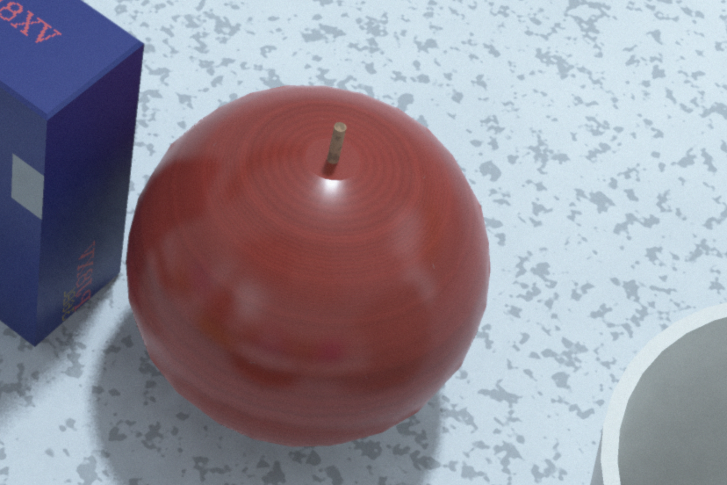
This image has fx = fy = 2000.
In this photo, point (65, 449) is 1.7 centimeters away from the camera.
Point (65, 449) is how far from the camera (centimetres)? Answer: Roughly 44.5 centimeters. The 1.7 centimeters figure must have the wrong number or unit.
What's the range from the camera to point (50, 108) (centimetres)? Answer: about 39.8 centimeters
